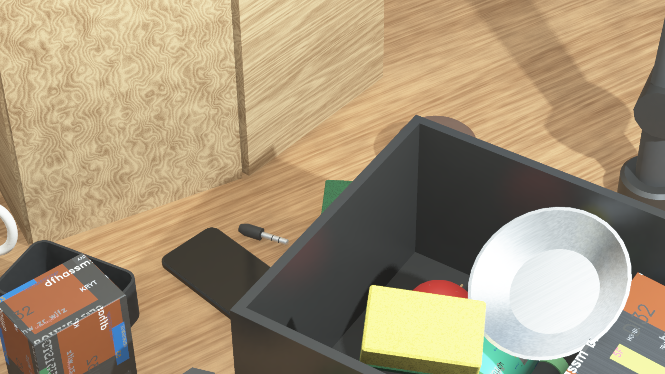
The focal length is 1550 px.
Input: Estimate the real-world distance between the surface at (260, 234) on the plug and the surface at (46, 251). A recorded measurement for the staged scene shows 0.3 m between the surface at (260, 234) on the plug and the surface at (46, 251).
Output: 0.3 m
